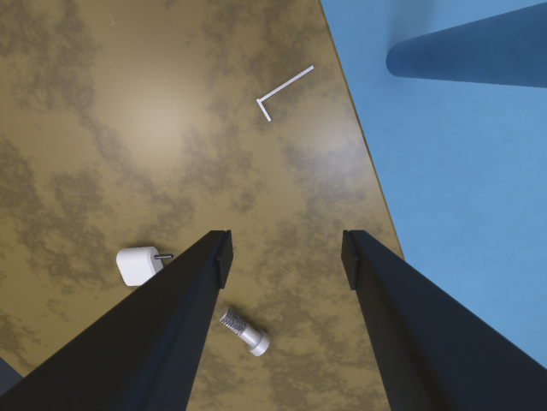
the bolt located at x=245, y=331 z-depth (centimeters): 30.9
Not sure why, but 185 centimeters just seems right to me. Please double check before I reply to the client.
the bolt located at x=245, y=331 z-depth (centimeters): 30.9
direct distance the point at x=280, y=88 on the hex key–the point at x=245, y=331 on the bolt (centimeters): 23.9
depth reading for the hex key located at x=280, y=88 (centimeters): 22.2
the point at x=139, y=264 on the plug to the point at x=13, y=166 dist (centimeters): 14.3
